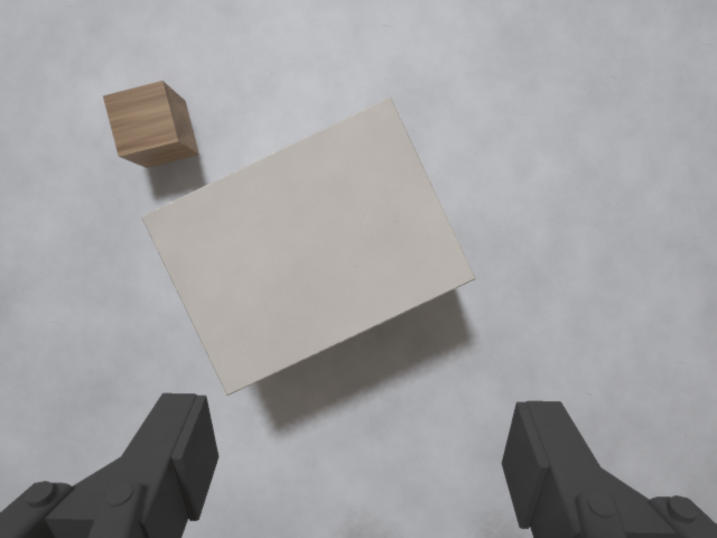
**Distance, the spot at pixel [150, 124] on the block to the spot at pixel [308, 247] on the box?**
5.1 inches

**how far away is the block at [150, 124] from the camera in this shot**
11.5 inches

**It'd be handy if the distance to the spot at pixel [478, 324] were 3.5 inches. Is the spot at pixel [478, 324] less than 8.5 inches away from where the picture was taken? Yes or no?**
no

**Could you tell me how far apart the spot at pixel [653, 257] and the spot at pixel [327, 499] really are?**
11 inches

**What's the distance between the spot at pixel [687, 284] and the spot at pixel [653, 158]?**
3.5 inches

